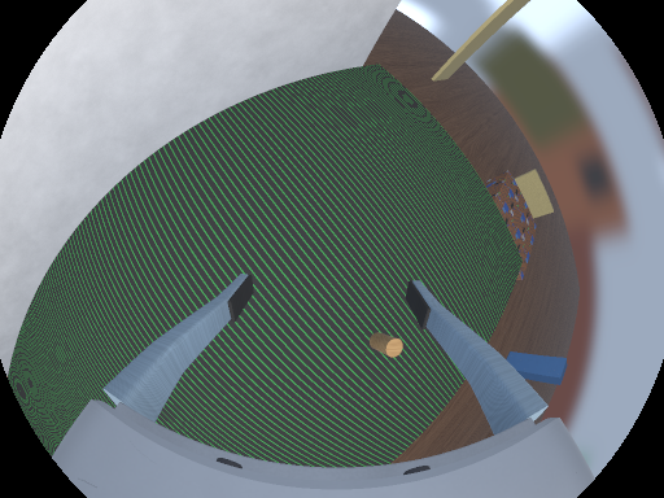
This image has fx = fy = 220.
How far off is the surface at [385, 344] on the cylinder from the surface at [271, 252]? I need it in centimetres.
19.4 centimeters
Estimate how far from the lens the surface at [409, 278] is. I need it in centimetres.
33.9 centimeters
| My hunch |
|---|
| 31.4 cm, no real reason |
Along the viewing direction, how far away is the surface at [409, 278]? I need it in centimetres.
33.9 centimeters
